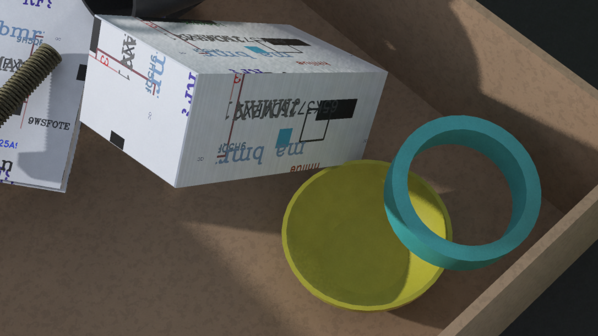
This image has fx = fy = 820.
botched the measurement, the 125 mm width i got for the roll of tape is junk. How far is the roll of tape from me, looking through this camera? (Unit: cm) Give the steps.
True size ≈ 9.4 cm
Endpoints: (407, 139), (515, 247)
Size in pixels = √((515 − 407)² + (247 − 139)²) = 153 px
Distance from the camera = focal length × true size ÷ size in pixels = 820 × 9.4 ÷ 153 = 50.4 cm
